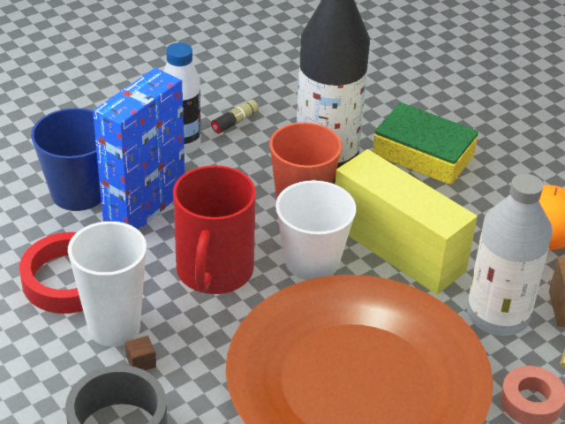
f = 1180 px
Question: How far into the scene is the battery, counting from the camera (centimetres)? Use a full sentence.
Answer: In camera coordinates, the battery has a depth of 146.7 centimeters.

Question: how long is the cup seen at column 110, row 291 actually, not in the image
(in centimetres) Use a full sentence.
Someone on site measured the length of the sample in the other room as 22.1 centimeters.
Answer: Along its longest axis, the cup seen at column 110, row 291 measures 12.6 centimeters.

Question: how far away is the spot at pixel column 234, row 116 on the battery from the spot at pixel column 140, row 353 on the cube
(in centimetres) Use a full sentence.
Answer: As the crow flies, the spot at pixel column 140, row 353 on the cube to the spot at pixel column 234, row 116 on the battery is 40.7 centimeters.

